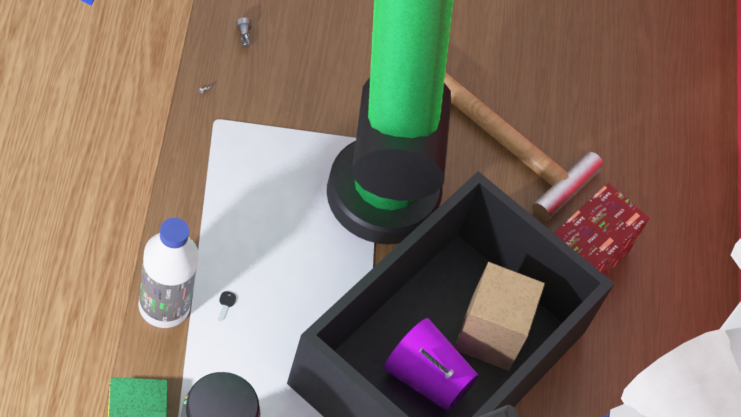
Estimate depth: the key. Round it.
roughly 1.9 m
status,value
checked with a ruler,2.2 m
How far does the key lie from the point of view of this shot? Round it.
2.2 m
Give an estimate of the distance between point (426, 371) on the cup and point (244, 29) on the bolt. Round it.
roughly 0.6 m
